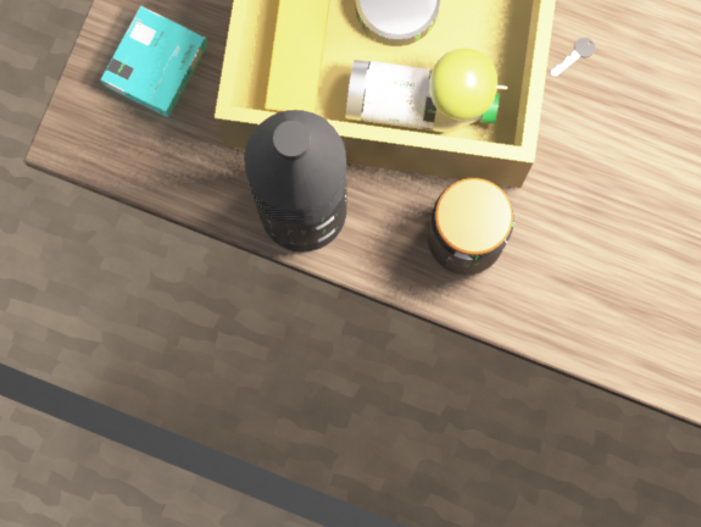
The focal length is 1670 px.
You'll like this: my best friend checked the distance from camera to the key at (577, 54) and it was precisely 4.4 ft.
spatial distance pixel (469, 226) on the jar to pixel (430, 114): 0.4 ft.
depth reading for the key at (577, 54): 4.4 ft.
